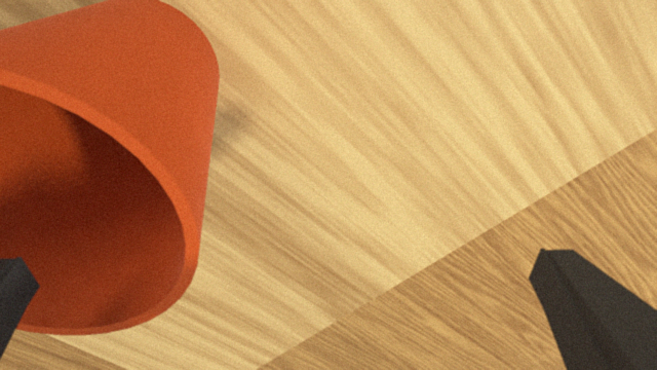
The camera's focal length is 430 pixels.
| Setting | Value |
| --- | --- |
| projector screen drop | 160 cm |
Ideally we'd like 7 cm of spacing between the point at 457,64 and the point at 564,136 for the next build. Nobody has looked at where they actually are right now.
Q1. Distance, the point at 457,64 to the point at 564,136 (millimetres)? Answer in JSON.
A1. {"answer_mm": 63}

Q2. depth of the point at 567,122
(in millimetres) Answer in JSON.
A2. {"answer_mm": 187}

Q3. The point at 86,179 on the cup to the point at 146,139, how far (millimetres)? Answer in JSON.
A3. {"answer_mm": 81}

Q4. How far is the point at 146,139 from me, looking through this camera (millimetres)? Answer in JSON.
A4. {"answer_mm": 83}

